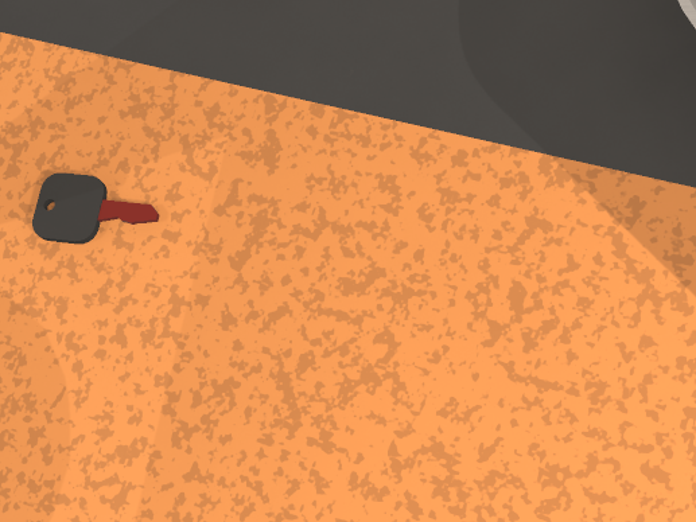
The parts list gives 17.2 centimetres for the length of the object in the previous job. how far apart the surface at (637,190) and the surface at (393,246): Approx. 7.5 centimetres.
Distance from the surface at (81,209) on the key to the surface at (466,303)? Approx. 13.3 centimetres.
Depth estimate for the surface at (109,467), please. Approx. 49.3 centimetres.
